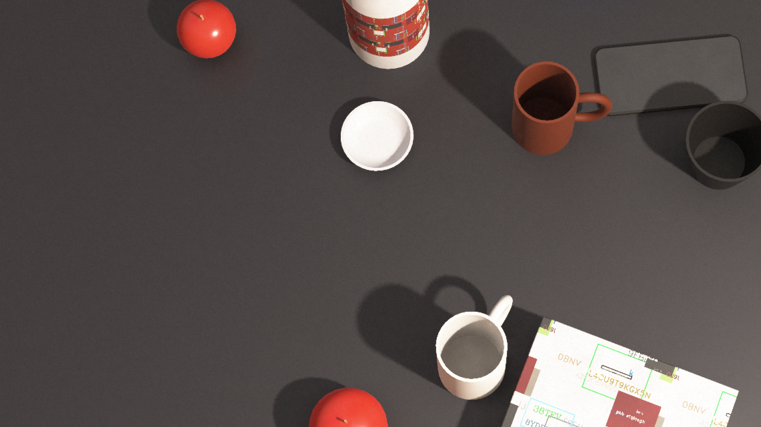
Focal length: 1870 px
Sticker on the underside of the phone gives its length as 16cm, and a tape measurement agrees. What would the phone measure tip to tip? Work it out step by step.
Actual span = 16.0 cm (from the question)
Answer: 16.0 cm
